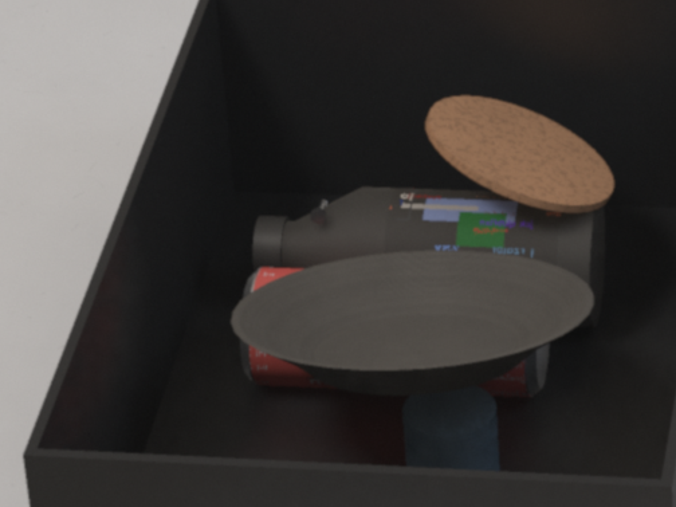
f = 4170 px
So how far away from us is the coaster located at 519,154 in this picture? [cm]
190 centimetres.
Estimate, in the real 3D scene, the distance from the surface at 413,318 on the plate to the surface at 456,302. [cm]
2 centimetres.
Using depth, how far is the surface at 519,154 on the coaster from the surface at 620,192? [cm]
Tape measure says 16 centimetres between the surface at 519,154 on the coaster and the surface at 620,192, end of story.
16 centimetres.
